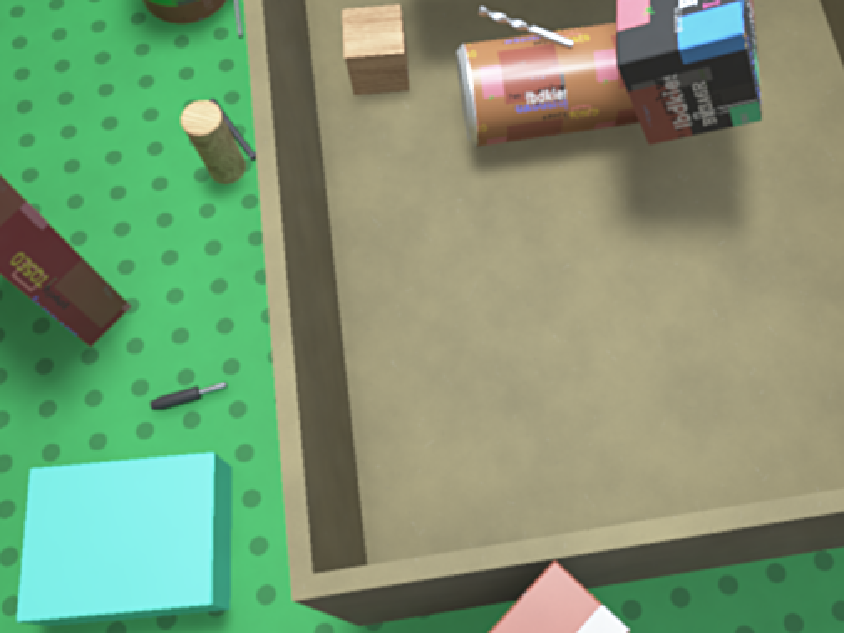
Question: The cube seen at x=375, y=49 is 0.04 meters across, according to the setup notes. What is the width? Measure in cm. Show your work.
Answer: Real span ≈ 4.0 cm (your figure)
So the width is 4.0 cm.
